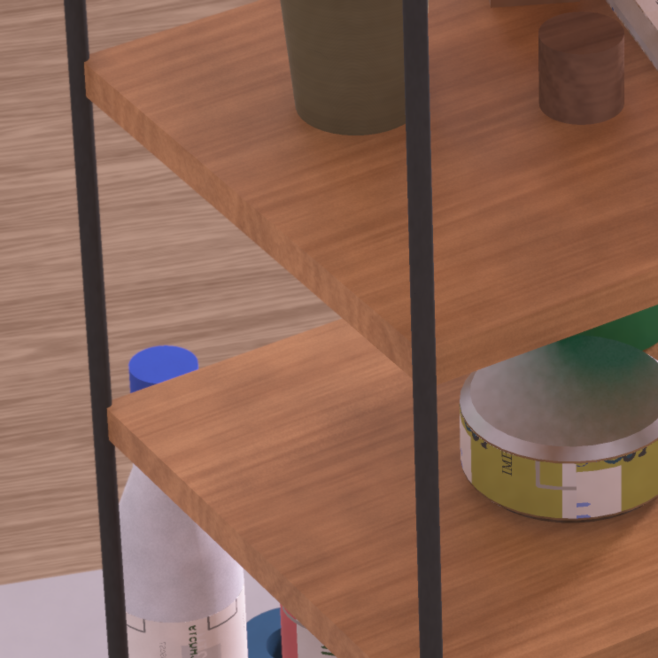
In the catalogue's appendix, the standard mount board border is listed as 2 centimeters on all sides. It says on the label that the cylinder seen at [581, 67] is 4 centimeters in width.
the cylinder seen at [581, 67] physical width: 4 centimeters
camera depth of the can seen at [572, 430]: 247 centimeters
